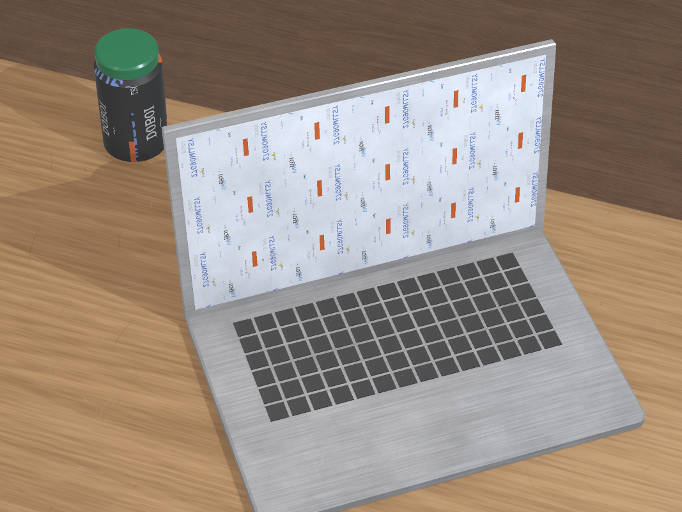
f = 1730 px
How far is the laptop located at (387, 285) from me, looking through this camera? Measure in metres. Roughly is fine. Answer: 1.5
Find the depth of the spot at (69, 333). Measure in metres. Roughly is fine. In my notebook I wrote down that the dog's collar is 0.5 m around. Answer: 1.5
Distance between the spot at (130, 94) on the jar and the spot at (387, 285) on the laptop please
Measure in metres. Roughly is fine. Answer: 0.3
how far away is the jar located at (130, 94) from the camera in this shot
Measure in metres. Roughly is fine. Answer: 1.6
